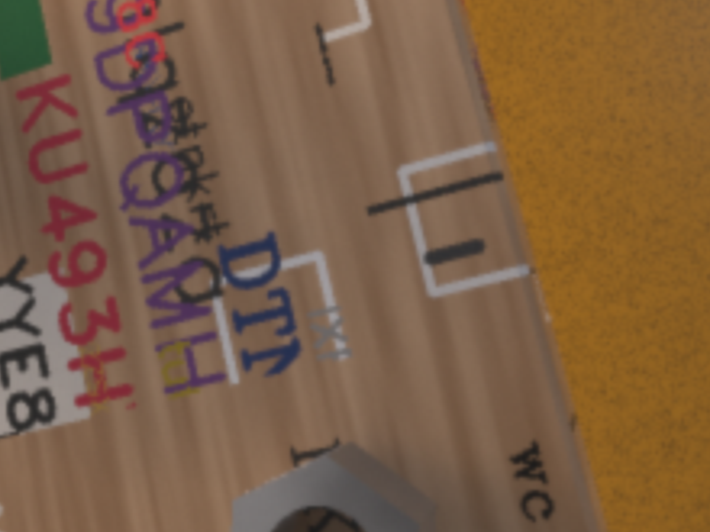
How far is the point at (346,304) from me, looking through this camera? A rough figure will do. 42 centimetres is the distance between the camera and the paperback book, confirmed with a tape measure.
Roughly 22 centimetres
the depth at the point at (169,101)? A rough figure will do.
Roughly 24 centimetres
